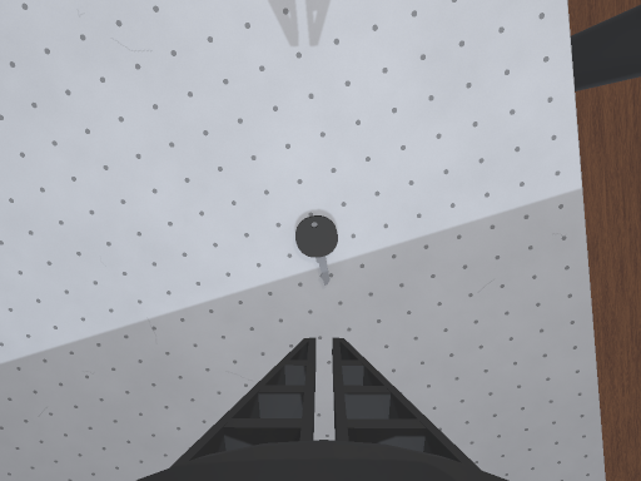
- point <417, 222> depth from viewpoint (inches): 8
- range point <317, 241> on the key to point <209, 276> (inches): 3
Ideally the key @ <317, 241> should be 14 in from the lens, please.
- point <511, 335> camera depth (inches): 9
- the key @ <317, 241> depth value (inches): 8
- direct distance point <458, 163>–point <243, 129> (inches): 5
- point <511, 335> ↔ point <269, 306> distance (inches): 7
